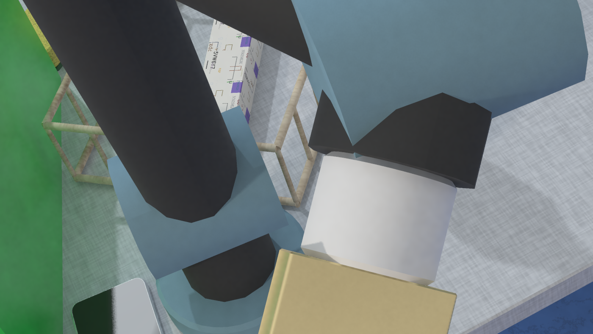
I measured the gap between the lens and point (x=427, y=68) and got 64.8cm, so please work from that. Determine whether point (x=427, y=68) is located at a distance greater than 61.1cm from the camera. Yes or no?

Yes

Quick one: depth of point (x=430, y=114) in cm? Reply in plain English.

The camera is 65.7cm from point (x=430, y=114).

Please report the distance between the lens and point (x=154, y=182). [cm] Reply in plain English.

Depth: 106.5cm.

